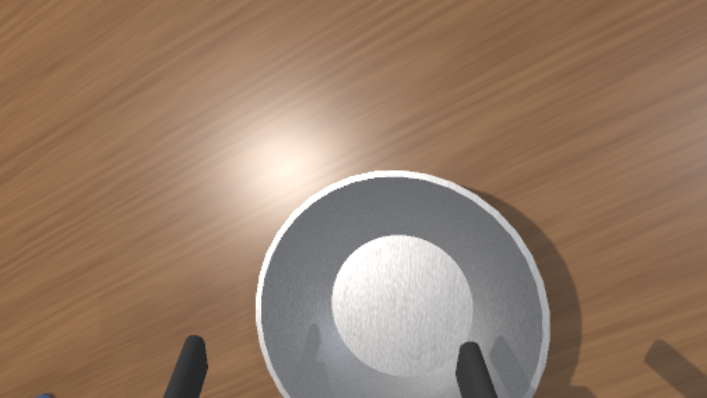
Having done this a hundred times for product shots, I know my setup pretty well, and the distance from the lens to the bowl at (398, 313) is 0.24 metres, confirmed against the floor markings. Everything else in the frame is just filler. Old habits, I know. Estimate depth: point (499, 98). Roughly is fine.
0.24 metres.
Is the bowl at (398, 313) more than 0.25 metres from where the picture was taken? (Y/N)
N.
